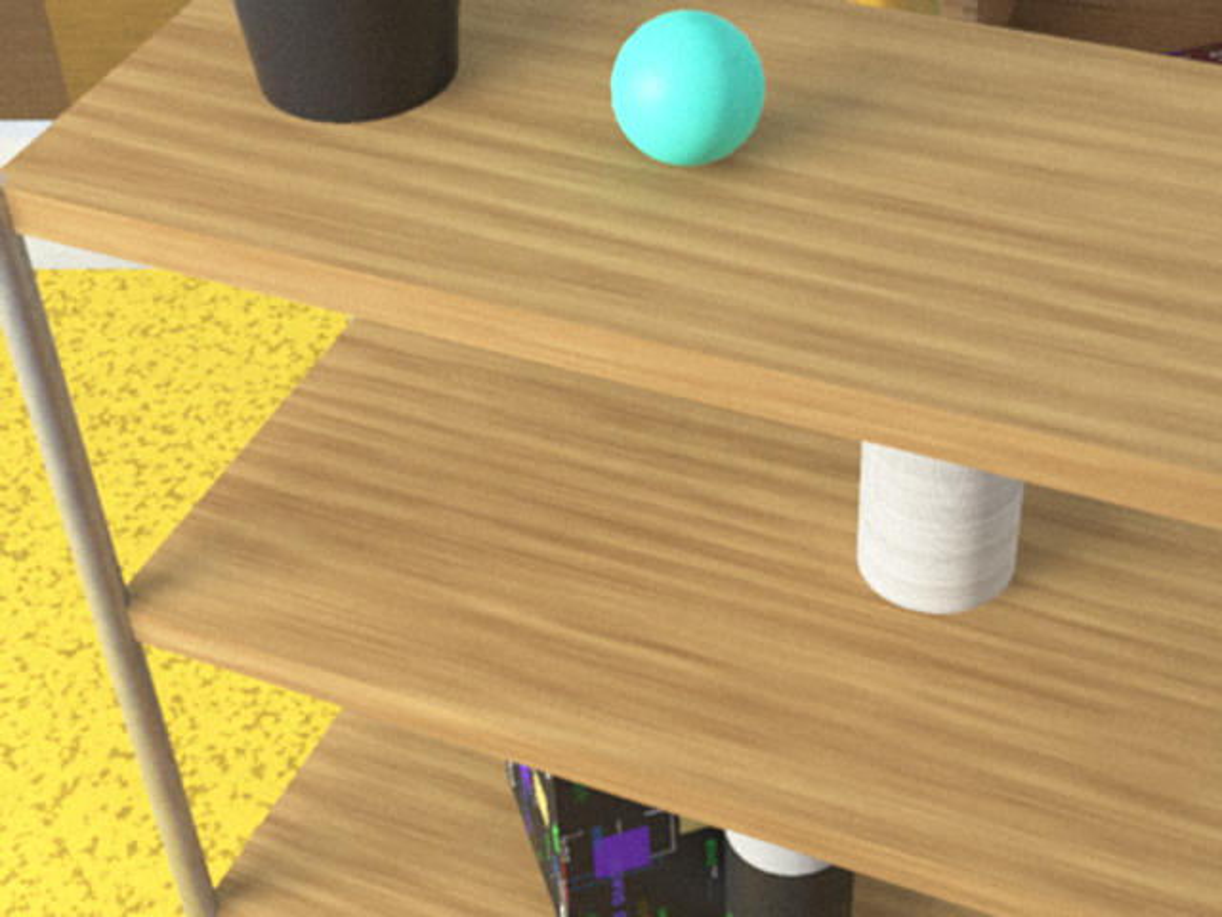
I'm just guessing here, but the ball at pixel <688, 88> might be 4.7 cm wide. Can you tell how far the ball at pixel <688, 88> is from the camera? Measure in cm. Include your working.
Actual size: about 3.9 cm
Endpoints: (634, 141), (742, 33)
Size in the image = sqrt((742 - 634)^2 + (141 - 33)^2) = 153 px
Focal length: about 2060 px
Depth = focal length * actual size / size in the image = 2060 * 3.9 / 153 = 52.5 cm
